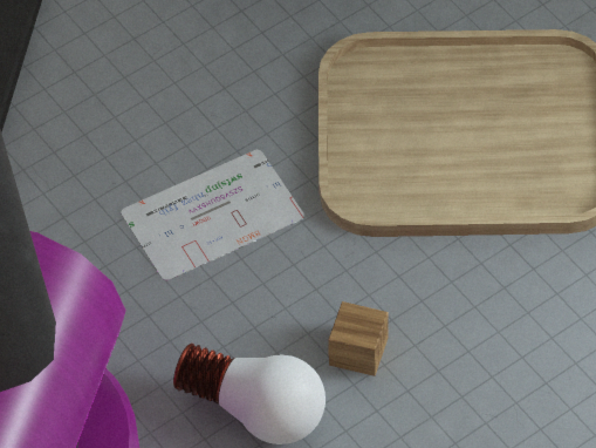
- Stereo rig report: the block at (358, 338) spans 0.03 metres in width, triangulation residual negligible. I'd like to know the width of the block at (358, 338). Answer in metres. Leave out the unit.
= 0.03
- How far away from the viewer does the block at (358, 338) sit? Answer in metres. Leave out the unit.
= 1.55
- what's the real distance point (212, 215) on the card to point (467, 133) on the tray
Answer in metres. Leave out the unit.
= 0.16
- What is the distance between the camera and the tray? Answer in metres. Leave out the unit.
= 1.66
